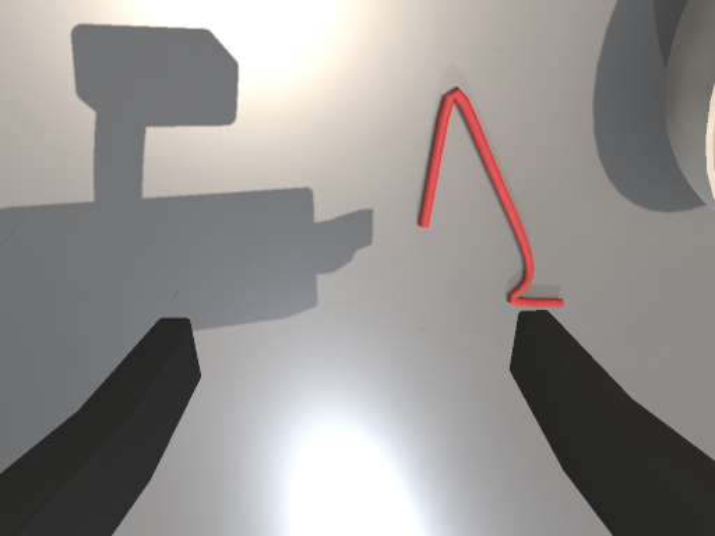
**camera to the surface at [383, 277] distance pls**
0.207 m.

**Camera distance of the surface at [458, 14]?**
0.162 m.

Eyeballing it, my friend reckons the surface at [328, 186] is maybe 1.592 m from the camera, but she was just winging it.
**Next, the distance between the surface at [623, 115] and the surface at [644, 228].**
0.072 m.

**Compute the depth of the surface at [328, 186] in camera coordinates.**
0.178 m.

